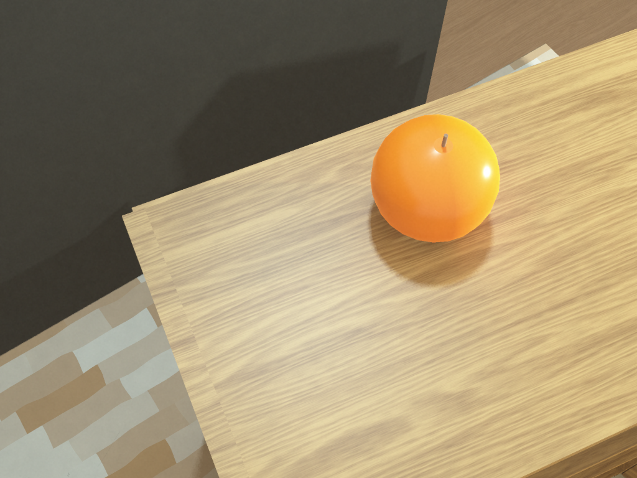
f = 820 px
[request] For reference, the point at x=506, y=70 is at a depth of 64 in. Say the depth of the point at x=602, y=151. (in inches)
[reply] 28.6 in.
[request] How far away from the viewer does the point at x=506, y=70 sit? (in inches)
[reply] 64 in, going by the figure you gave.
